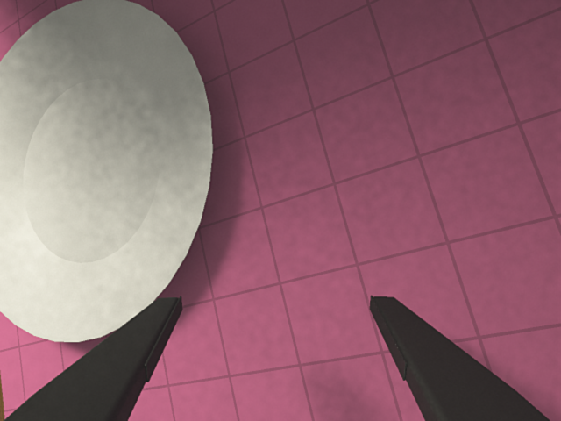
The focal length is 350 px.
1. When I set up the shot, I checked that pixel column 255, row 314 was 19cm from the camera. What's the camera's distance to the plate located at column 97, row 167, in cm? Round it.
~24cm
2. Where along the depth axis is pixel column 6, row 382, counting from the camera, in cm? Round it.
~26cm
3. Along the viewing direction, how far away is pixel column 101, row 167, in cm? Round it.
~23cm
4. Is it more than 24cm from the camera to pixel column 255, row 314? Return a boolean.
False
